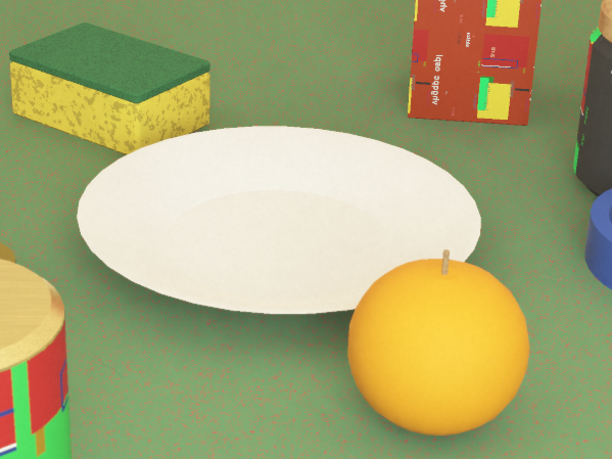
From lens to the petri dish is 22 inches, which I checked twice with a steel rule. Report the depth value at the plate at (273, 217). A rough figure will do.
30 inches
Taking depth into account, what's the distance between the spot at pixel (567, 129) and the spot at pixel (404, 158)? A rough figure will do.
5 inches
